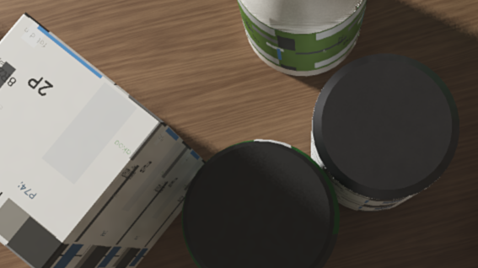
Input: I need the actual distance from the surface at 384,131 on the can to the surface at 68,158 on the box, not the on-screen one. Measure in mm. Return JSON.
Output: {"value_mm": 143}
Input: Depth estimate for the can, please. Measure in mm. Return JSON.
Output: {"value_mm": 428}
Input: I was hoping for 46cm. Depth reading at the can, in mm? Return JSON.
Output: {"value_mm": 428}
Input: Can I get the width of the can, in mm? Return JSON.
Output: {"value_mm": 66}
